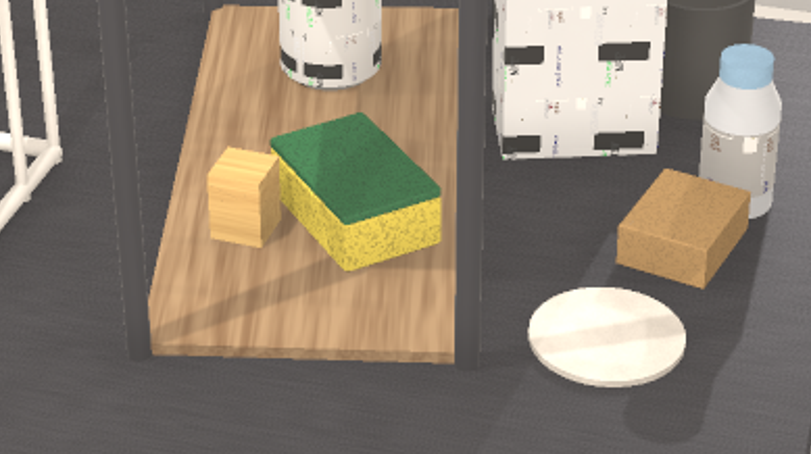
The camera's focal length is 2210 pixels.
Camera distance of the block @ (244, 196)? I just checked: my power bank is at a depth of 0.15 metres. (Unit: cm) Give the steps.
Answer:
Physical span ≈ 4.3 cm
Endpoints: (209, 197), (280, 197)
Apparent span = 280 - 209 = 71 px
Distance from the camera = focal length · physical span / apparent span = 2210 · 4.3 / 71 = 133.8 cm
